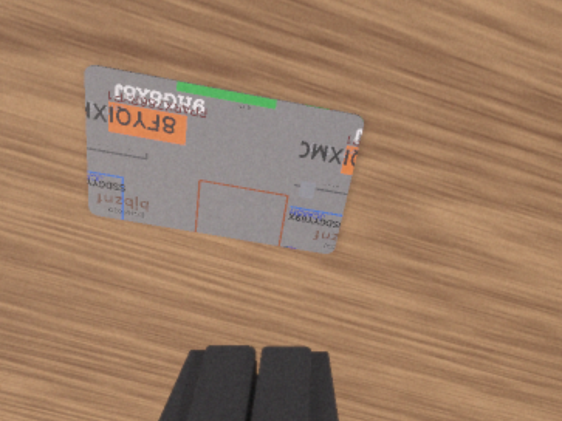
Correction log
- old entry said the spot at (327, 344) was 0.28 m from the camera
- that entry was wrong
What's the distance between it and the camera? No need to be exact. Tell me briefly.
Maybe 0.23 m.
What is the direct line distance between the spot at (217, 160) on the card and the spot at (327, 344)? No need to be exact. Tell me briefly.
About 0.09 m.
